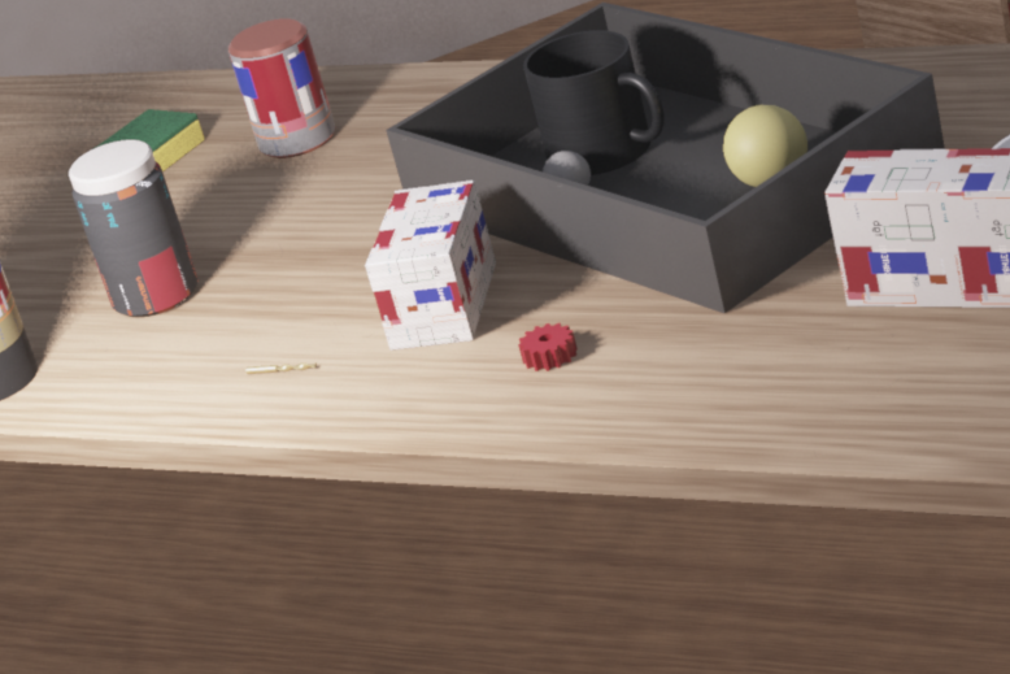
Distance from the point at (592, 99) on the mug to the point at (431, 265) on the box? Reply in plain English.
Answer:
Somewhere around 0.26 metres.
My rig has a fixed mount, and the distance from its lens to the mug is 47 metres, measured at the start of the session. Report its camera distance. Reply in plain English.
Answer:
I think there's been a mix-up: it looks like 2.03 metres, not 47 metres.
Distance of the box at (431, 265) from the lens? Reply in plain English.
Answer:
Its depth is about 1.84 metres.
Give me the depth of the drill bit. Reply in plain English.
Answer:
Its depth is about 1.89 metres.
